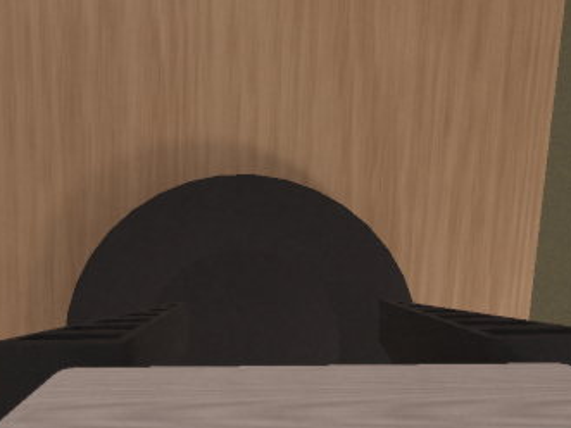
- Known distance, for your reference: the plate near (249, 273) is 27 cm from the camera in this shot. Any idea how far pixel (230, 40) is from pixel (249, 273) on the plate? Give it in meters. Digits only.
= 0.17
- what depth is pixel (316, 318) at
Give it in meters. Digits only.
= 0.276
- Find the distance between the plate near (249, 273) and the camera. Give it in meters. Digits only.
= 0.27
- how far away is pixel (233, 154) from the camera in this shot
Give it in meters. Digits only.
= 0.269
